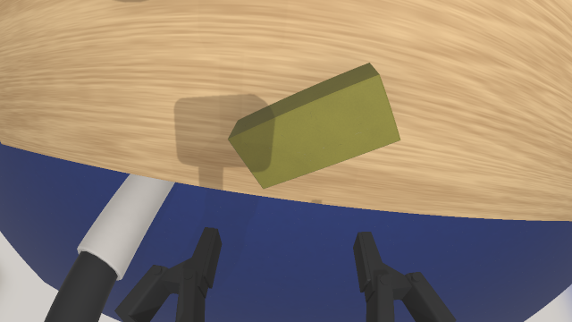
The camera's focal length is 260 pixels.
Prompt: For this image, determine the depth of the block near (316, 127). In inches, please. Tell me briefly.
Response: Approximately 5.7 in.

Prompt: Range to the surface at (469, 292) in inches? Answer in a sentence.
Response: I'd say 62.9 in.

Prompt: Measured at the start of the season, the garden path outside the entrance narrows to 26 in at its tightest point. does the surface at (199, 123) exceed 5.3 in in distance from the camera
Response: yep

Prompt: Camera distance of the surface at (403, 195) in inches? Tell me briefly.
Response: Maybe 8 in.

